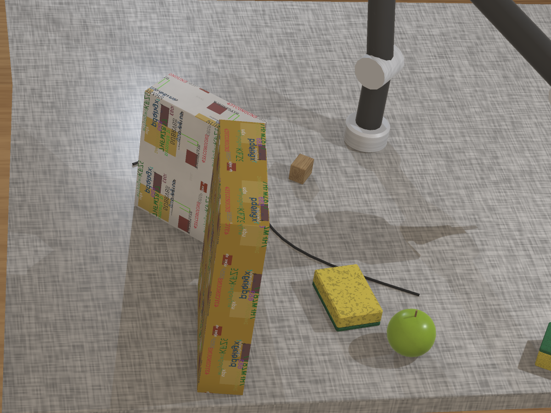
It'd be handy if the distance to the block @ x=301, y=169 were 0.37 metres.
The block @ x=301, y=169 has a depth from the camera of 2.46 metres.
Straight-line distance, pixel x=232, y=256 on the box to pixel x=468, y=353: 0.42 metres.
